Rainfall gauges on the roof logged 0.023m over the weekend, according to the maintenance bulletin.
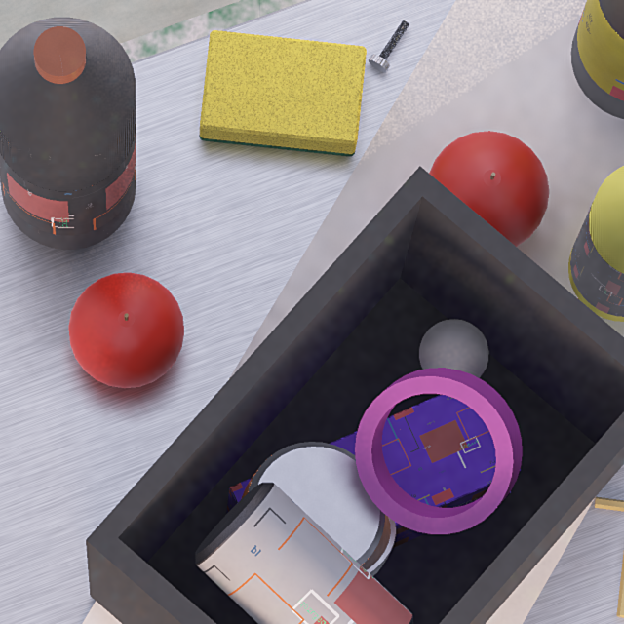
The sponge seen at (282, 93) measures 0.07m across.
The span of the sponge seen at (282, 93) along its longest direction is 0.1m.
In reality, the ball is 0.04m wide.
